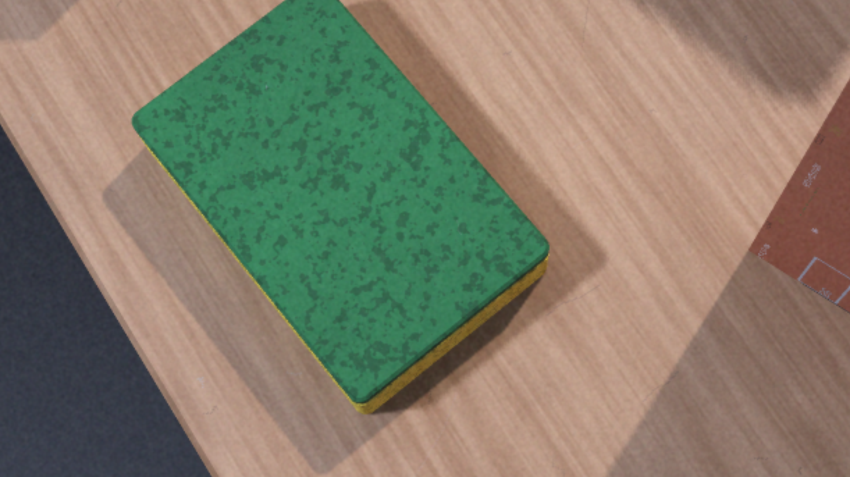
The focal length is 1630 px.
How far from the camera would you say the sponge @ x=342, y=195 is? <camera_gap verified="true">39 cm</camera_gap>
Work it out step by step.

Distance from the camera ≈ 39.0 cm, as given
Answer: 39.0 cm
